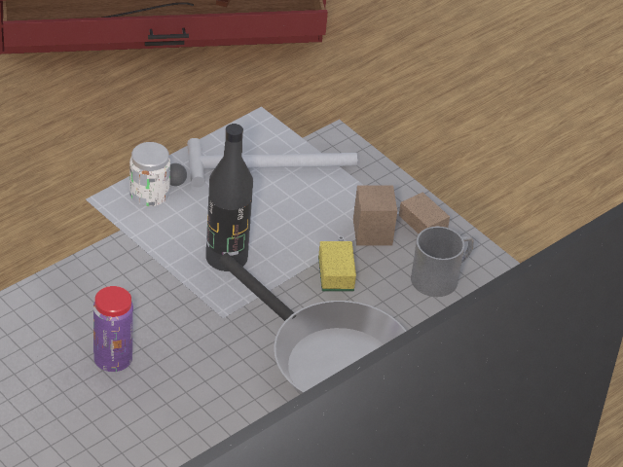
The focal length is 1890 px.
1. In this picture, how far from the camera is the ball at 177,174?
Close to 349 centimeters.
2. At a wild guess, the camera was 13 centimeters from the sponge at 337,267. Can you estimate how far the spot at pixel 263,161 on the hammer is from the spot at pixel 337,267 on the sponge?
It's about 32 centimeters.
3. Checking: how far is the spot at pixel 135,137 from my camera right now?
Maybe 481 centimeters.
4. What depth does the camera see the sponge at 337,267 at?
It's 333 centimeters away.
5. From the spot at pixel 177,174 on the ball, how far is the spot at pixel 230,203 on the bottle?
~27 centimeters
